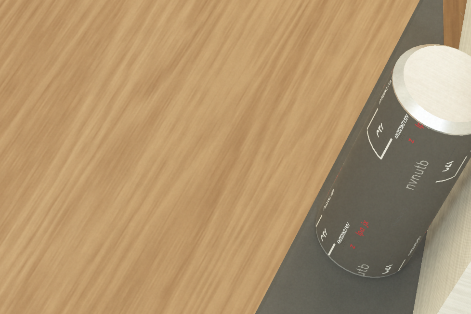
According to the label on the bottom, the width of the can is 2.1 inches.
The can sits 40.1 inches from the camera.
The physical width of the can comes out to 2.1 inches.
